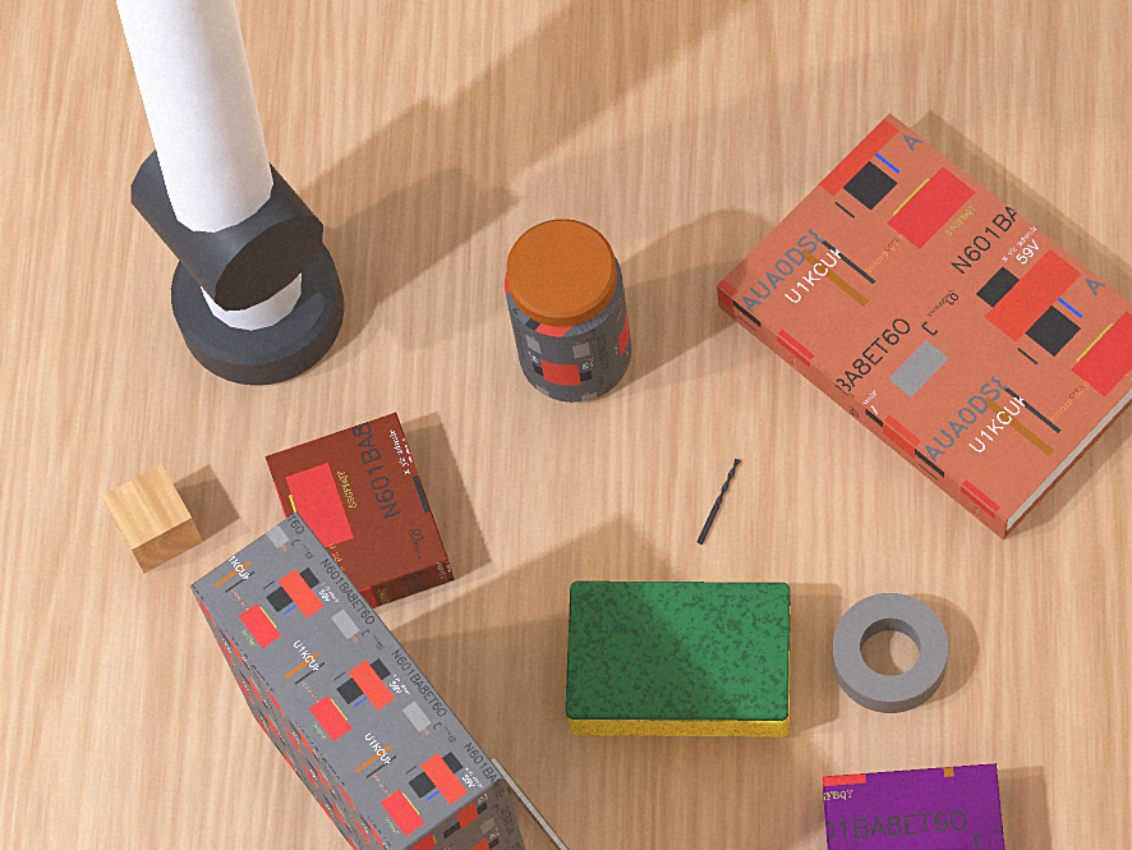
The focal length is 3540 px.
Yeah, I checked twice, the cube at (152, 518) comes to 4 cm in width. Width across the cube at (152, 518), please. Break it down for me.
Actual span = 4.0 cm (given)
No estimate is needed, so the answer is 4.0 cm.
